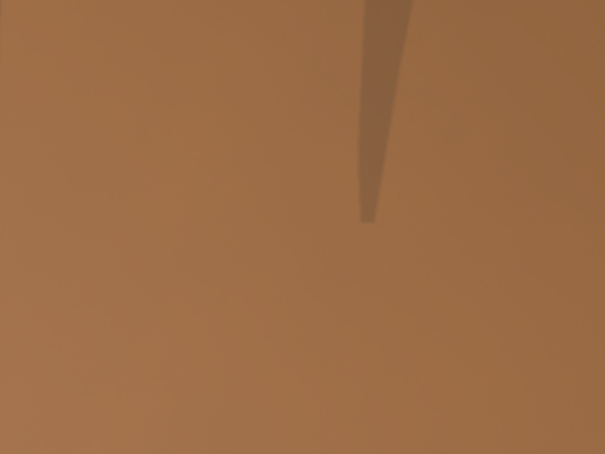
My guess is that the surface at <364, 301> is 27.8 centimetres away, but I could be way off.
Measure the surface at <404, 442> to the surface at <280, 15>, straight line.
about 12.5 centimetres
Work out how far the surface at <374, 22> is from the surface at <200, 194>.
about 7.4 centimetres
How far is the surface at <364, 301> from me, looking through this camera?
about 24.2 centimetres
